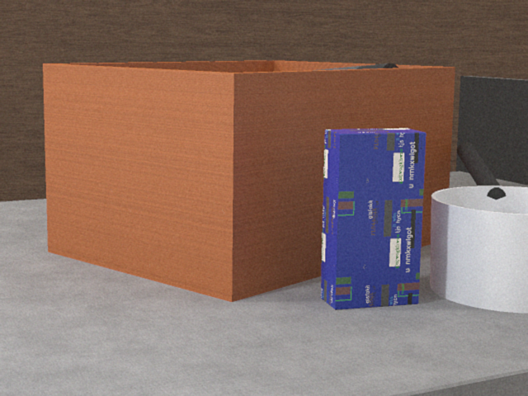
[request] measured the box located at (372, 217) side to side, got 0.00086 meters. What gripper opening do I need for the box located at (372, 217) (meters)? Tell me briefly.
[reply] About 0.094 meters, going by the photo. Is 0.00086 meters a typo?
